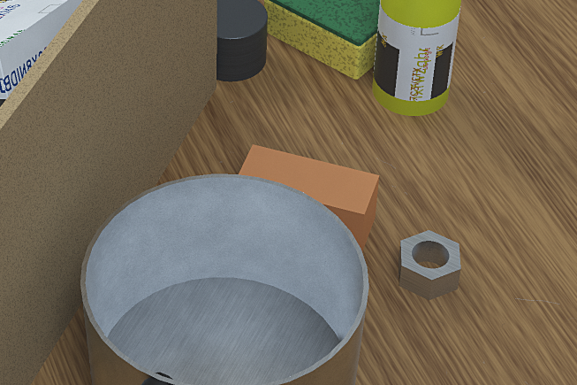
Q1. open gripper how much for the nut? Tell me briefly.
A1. It measures about 4 centimeters.

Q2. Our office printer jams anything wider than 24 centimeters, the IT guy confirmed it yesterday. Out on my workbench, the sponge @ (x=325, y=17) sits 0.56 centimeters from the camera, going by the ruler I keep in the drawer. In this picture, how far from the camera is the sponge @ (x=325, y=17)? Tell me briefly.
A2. About 119.3 centimeters, going by the photo. Is 0.56 centimeters a typo?

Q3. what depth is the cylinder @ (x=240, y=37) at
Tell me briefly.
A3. Roughly 117.1 centimeters.

